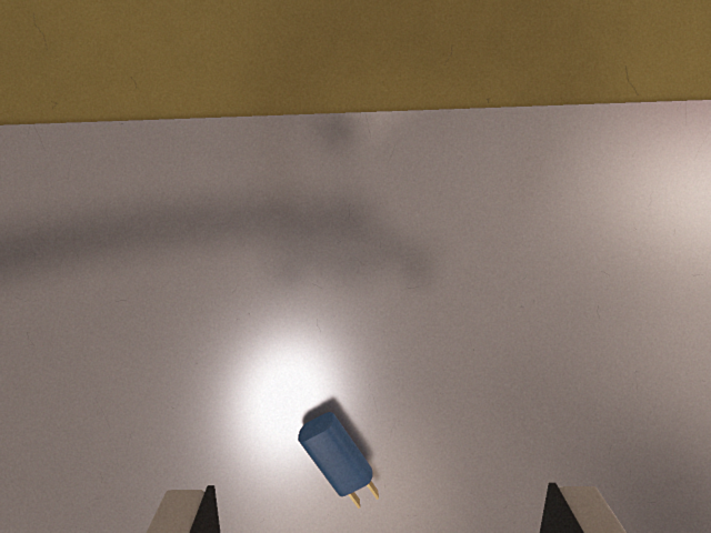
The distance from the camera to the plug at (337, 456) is 24.7 cm.
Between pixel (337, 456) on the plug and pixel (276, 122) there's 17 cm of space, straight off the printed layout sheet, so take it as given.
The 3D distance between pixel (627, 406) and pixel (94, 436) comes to 29.4 cm.
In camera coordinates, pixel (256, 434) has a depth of 24.5 cm.
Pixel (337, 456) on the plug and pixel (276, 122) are 17 cm apart.
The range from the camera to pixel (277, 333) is 22.8 cm.
